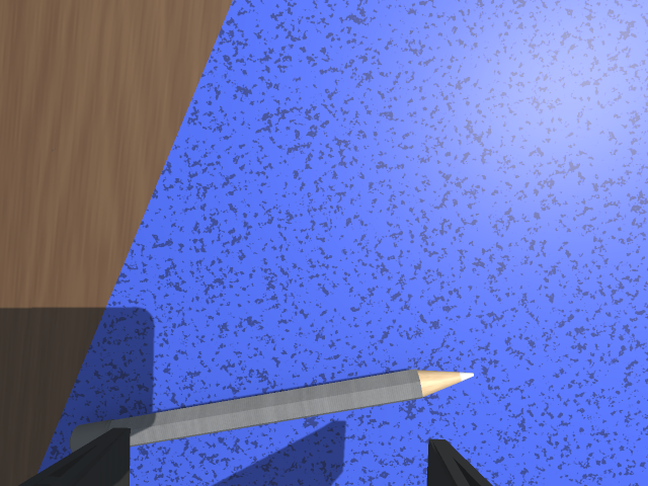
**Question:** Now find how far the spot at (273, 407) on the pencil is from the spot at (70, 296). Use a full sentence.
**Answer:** Taking depth into account, the spot at (273, 407) on the pencil and the spot at (70, 296) are 0.081 meters apart.

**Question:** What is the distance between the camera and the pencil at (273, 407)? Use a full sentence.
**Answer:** Relative to the camera, the pencil at (273, 407) sits at a depth of 0.149 meters.

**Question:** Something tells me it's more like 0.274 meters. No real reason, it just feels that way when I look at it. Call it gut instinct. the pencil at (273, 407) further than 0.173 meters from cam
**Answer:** no

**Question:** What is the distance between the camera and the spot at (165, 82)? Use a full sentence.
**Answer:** The distance between the lens and the spot at (165, 82) is 0.152 meters.

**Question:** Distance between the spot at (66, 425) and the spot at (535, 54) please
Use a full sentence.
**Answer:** The 3D distance between the spot at (66, 425) and the spot at (535, 54) comes to 0.205 meters.

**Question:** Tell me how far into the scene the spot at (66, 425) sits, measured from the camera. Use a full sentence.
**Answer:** The scene depth at the spot at (66, 425) is 0.163 meters.

